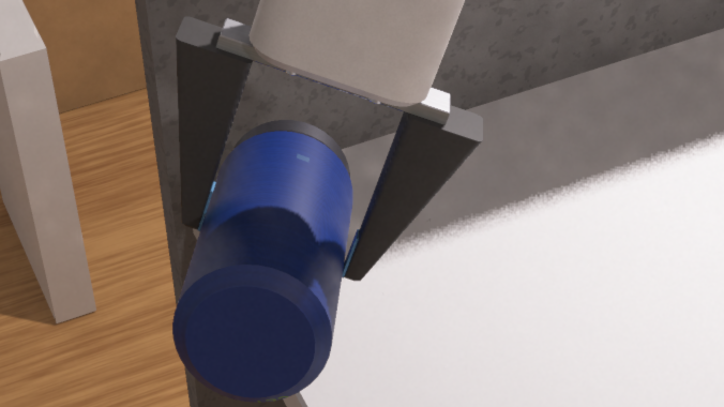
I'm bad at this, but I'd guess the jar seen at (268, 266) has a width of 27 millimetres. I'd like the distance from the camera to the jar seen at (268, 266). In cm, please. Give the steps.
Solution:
True size: about 5.9 cm
Endpoints: (194, 249), (341, 271)
Apparent size = sqrt((341 - 194)^2 + (271 - 249)^2) = 149 px
Focal length: about 1640 px
Depth = focal length * true size / apparent size = 1640 * 5.9 / 149 = 64.9 cm
